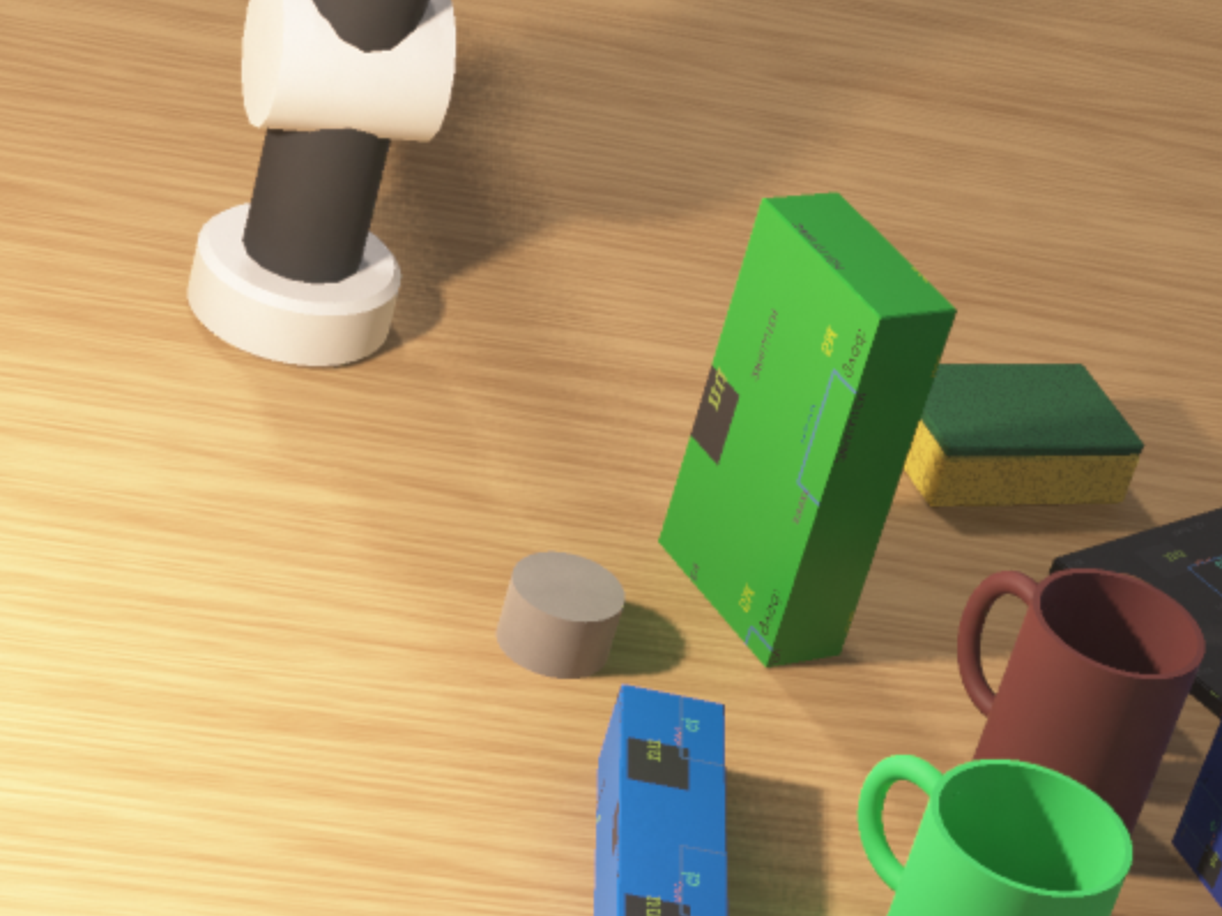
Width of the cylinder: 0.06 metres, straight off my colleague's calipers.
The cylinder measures 0.06 metres across.
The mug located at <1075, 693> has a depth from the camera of 1.98 metres.
